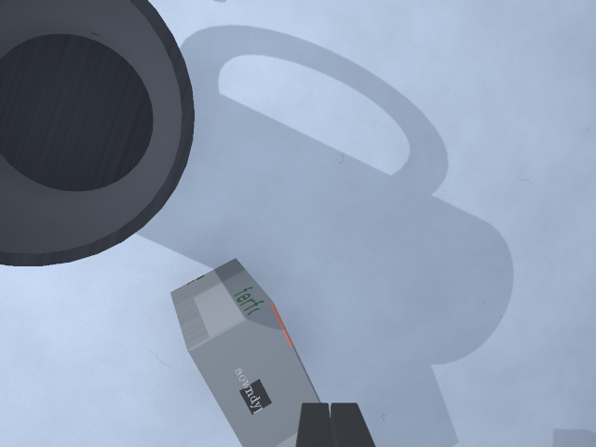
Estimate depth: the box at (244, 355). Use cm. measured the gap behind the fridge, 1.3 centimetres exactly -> 17.9cm
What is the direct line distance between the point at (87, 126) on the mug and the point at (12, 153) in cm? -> 3.1cm
